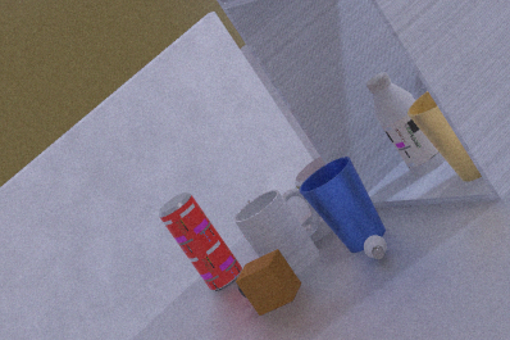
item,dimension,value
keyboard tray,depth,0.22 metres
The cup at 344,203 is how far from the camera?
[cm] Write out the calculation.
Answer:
Physical size ~ 11.1 cm
Edge pixels: (319, 168), (368, 236)
Apparent size = sqrt((368 - 319)**2 + (236 - 168)**2) = 84 px
Focal length ~ 1830 px
Depth = focal length * physical size / apparent size = 1830 * 11.1 / 84 = 241.8 cm
